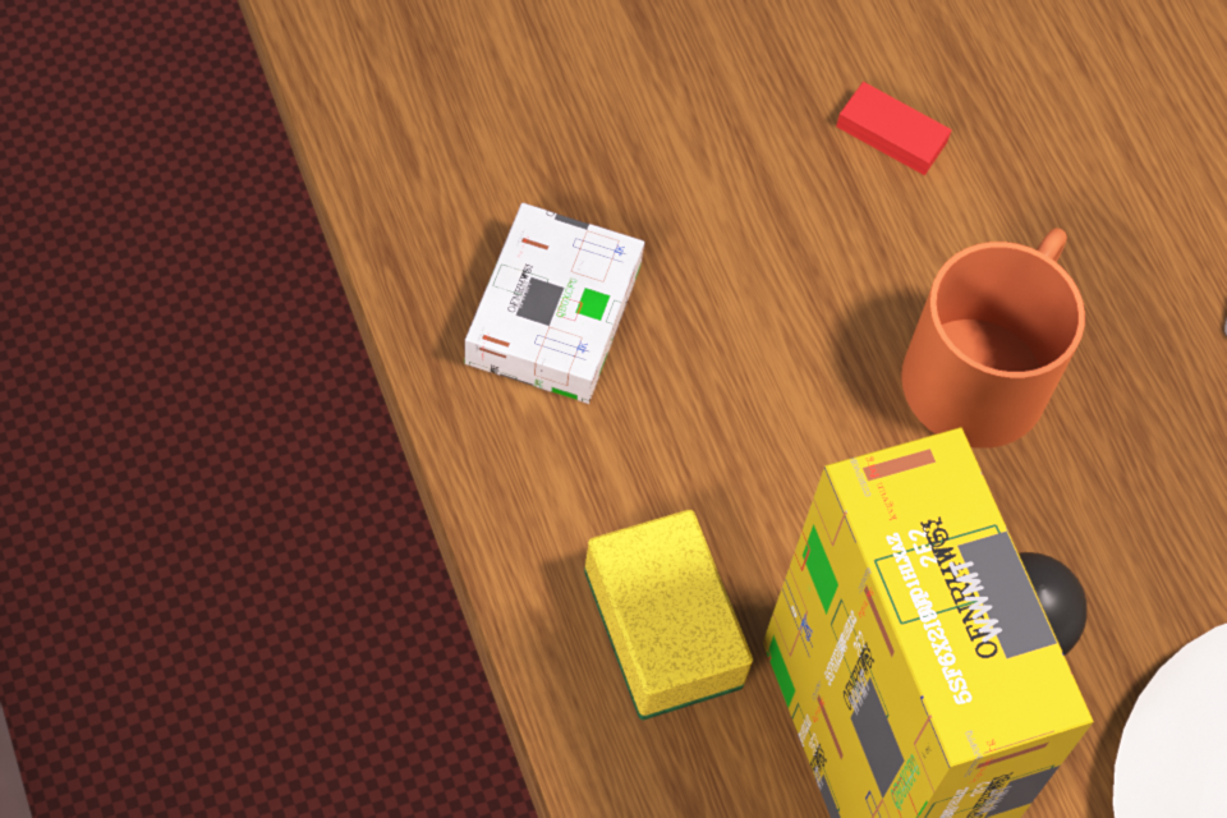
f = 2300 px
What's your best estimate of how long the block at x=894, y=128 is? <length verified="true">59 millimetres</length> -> 59 millimetres.
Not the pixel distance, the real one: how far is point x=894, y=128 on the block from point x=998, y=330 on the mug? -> Approx. 133 millimetres.
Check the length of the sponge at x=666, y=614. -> Approx. 92 millimetres.
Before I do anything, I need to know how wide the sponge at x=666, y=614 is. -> Approx. 61 millimetres.
